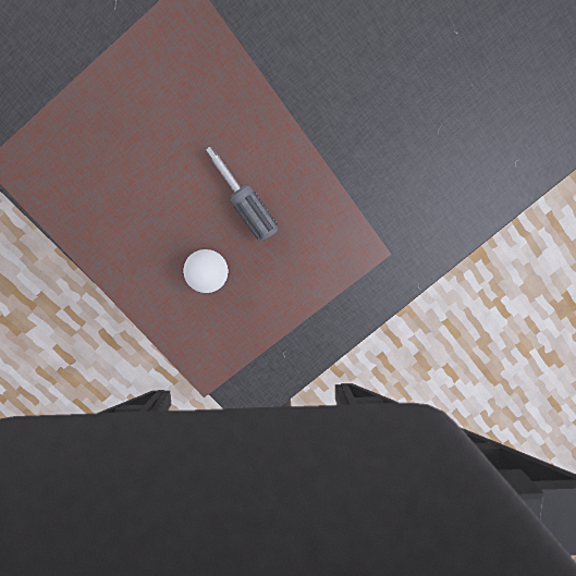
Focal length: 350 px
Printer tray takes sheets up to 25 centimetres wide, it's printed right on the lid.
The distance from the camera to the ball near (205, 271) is 32.3 centimetres.
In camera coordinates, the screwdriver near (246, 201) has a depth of 33 centimetres.
